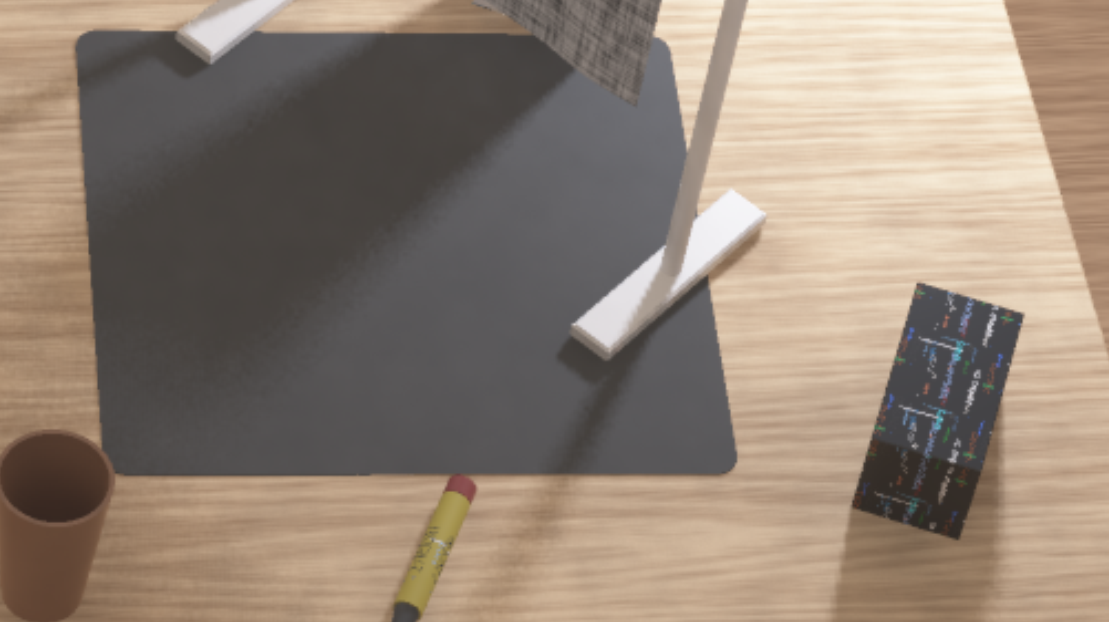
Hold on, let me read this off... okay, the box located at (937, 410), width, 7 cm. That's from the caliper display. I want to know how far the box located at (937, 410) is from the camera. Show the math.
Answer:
Actual span ≈ 7.0 cm (given)
Opposite edges: (883, 395), (992, 427)
Apparent span = √((992 - 883)² + (427 - 395)²) = 114 px
Focal length ≈ 5310 px
Depth = focal length · actual span / apparent span = 5310 · 7.0 / 114 = 326.1 cm
